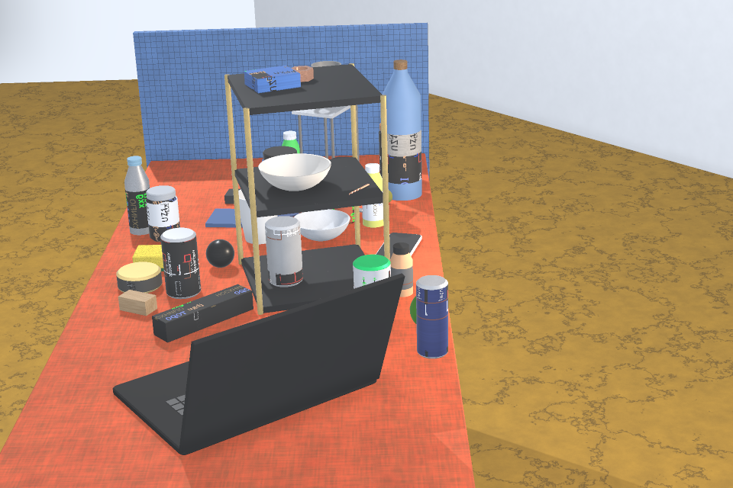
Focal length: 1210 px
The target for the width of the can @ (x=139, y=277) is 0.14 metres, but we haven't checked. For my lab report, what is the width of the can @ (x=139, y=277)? 0.08 metres
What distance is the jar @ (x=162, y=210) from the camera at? 2.5 metres
